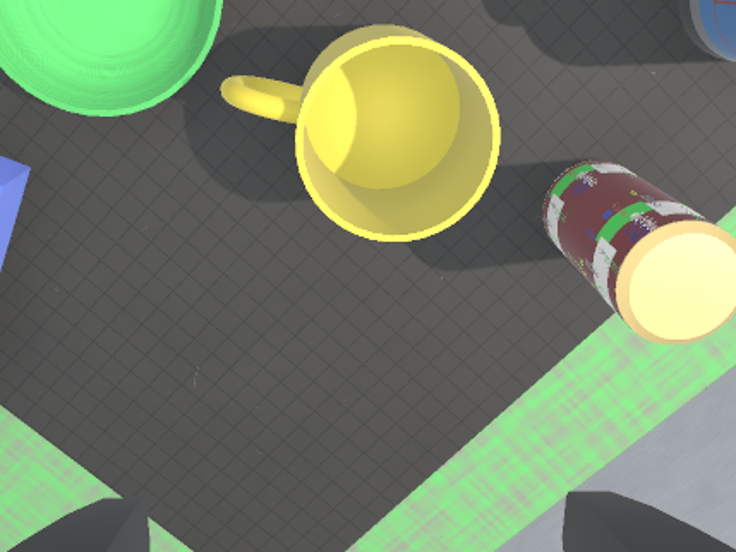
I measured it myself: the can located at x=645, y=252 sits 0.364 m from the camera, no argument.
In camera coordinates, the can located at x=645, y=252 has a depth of 0.364 m.
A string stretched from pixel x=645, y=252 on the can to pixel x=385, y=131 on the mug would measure 0.162 m.
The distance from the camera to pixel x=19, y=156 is 0.47 m.
